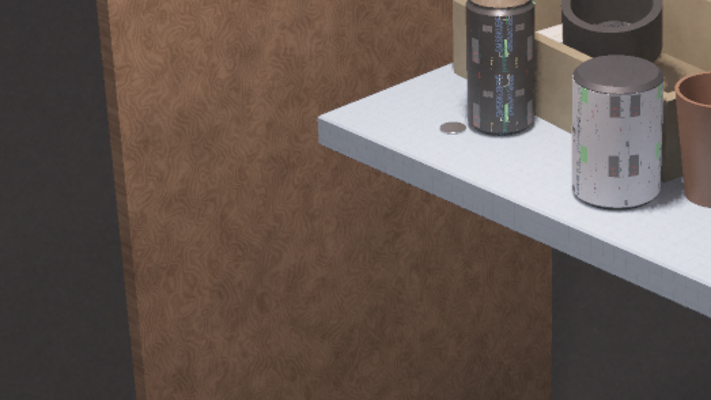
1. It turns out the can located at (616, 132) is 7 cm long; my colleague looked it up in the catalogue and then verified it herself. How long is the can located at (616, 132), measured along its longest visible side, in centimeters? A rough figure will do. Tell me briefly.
It's 7 cm long.
